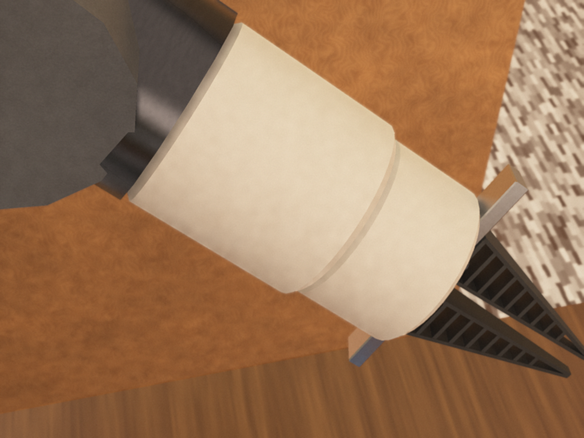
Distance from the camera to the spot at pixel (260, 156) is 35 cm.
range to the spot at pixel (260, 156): 35 cm
